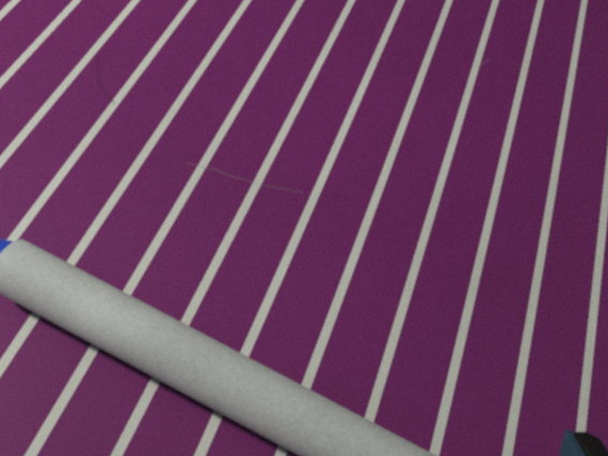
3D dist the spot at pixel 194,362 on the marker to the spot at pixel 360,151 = 3 inches
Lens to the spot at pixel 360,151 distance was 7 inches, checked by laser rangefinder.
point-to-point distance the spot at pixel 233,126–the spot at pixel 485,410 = 4 inches
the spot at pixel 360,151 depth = 7 inches
